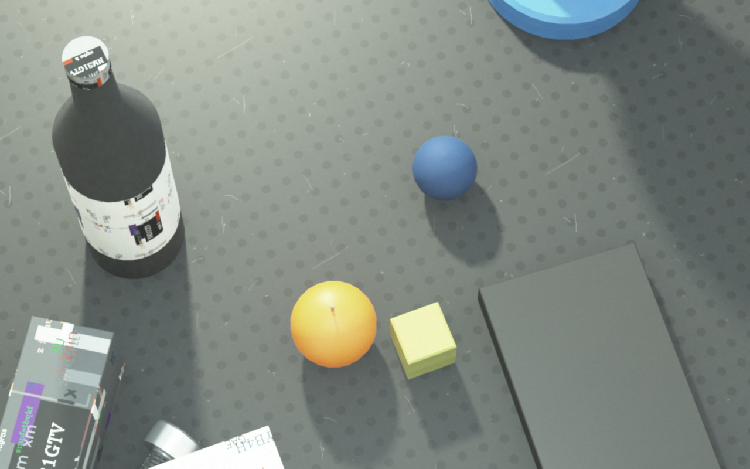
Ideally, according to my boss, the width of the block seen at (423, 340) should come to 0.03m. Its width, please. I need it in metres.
Approx. 0.04m.

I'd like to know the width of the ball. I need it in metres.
Approx. 0.05m.

